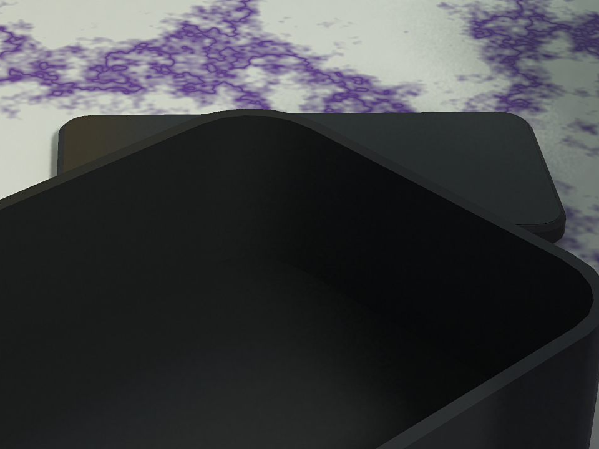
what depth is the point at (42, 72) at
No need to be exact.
68 cm
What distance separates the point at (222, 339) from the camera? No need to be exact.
54 cm
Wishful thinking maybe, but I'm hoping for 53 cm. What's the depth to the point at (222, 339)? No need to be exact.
54 cm
